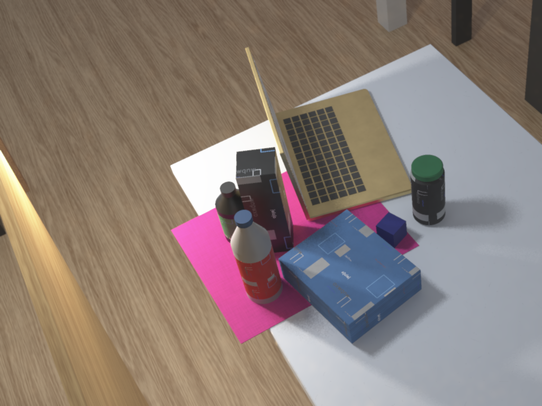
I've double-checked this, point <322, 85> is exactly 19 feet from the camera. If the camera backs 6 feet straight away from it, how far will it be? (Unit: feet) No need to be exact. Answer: 25 feet
